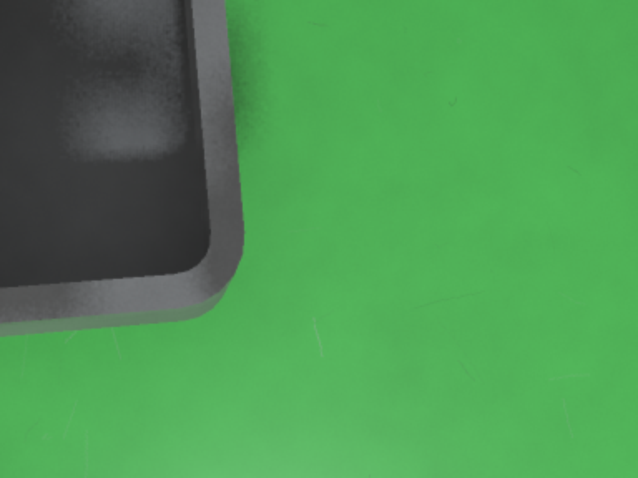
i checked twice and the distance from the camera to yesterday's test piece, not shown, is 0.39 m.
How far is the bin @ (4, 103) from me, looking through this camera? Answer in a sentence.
The bin @ (4, 103) sits about 0.27 m away.

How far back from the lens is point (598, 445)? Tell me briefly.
0.29 m from the camera.

